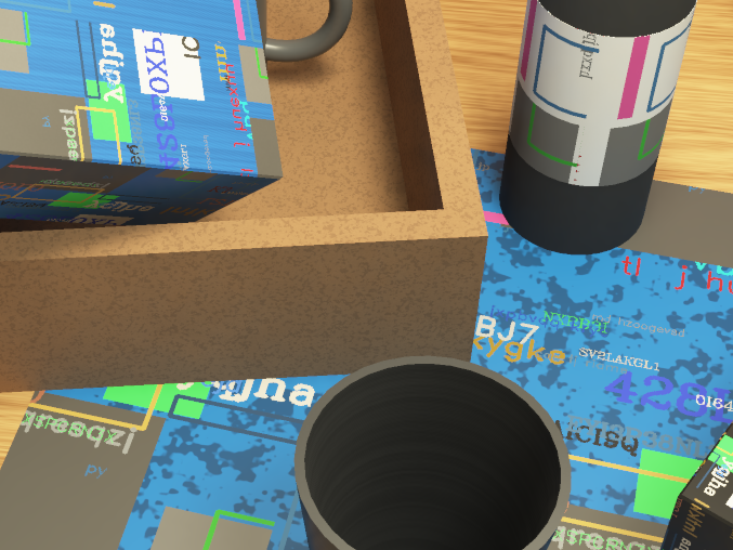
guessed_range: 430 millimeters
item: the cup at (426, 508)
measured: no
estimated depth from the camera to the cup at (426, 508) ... 541 millimeters
